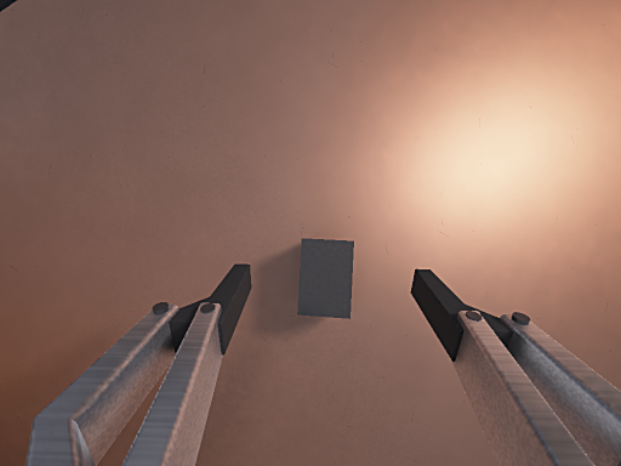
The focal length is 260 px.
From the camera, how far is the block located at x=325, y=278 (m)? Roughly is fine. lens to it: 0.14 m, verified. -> 0.14 m
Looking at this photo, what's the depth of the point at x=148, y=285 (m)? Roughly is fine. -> 0.19 m
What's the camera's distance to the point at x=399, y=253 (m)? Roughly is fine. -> 0.17 m
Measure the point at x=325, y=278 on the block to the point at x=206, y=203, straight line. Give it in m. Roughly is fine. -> 0.1 m
